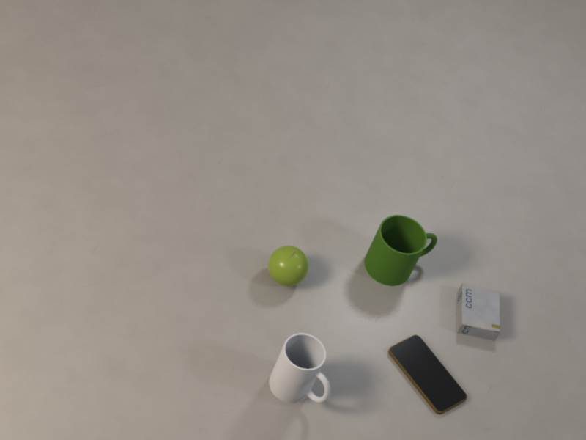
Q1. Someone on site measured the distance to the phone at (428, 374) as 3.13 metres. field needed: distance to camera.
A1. 3.13 metres.

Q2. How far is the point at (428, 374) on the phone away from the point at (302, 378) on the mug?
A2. 0.35 metres.

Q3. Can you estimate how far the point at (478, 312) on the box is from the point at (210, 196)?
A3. 0.69 metres.

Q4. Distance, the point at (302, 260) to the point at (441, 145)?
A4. 0.65 metres.

